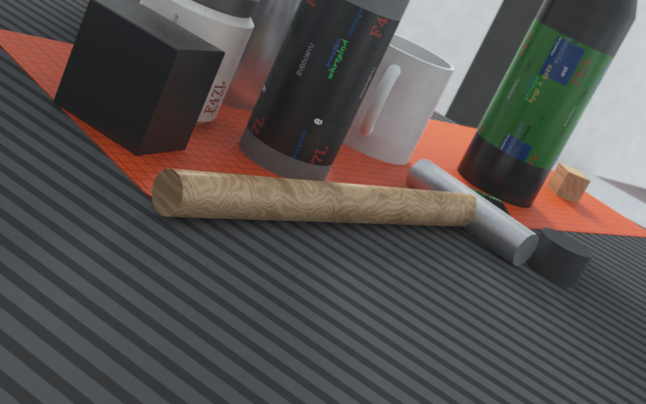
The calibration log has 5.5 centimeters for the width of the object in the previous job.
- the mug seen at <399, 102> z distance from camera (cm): 75
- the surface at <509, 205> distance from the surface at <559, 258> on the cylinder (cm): 15.7
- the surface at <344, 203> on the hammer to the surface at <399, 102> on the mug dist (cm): 20.8
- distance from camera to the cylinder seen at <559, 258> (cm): 66.6
